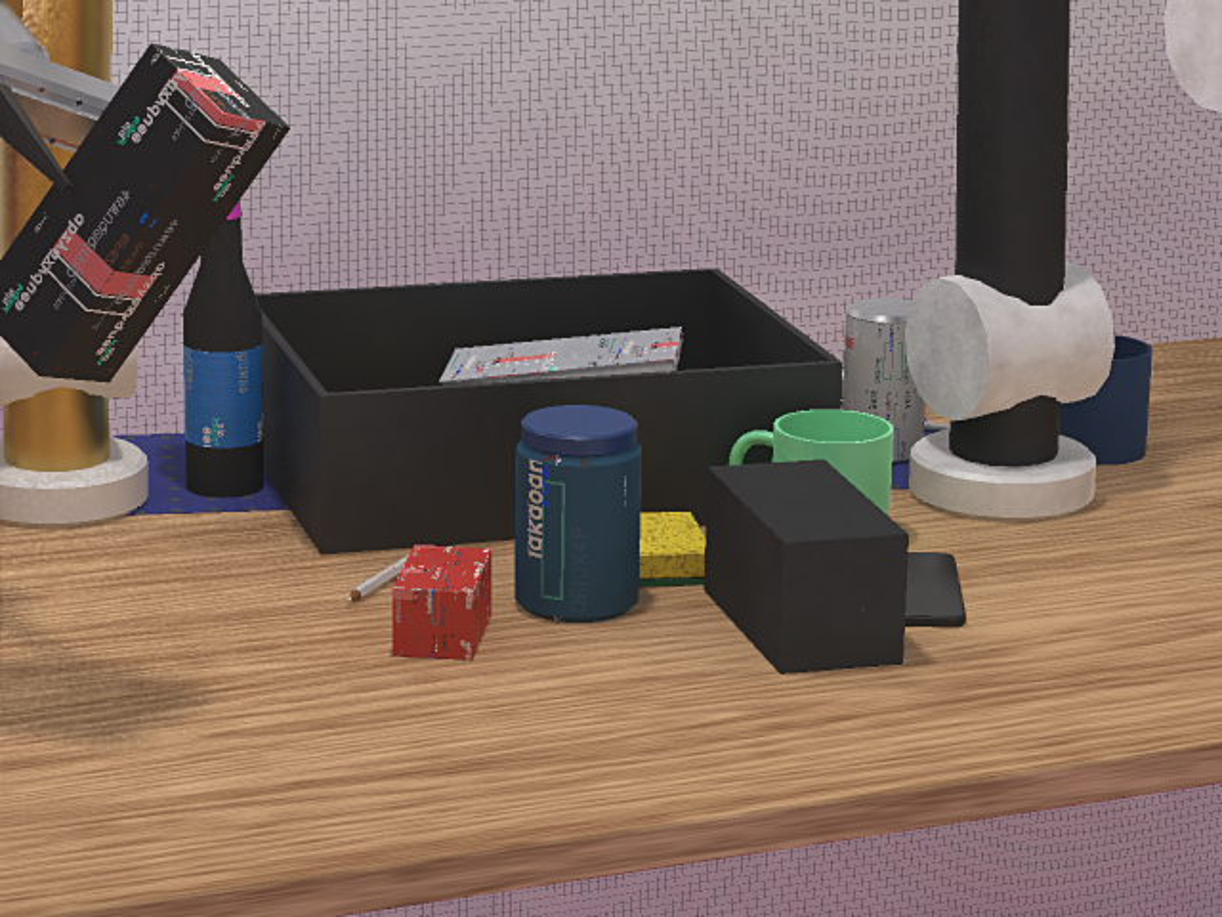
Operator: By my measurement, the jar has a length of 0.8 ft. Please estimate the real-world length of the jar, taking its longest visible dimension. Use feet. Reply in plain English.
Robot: I'll go with the given 0.8 ft.
